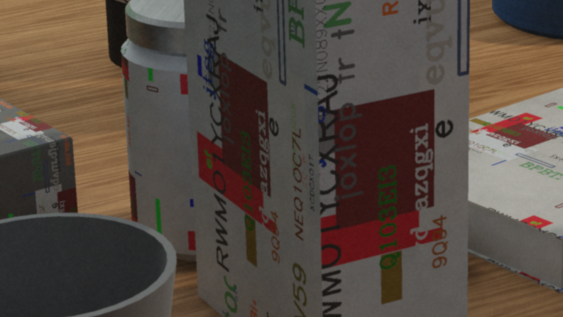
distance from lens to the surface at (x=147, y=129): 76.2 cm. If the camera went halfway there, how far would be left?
38.1 cm.

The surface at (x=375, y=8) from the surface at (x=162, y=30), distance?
Approx. 15.3 cm.

